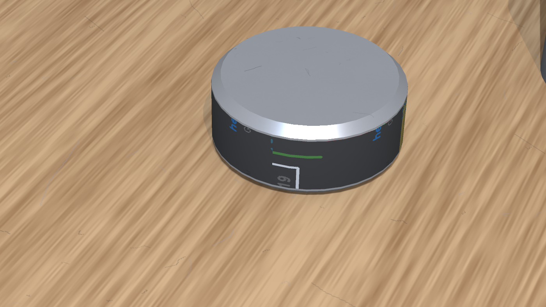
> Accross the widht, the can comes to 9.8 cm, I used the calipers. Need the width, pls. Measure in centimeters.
9.8 cm
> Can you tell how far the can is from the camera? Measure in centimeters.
about 62.9 cm
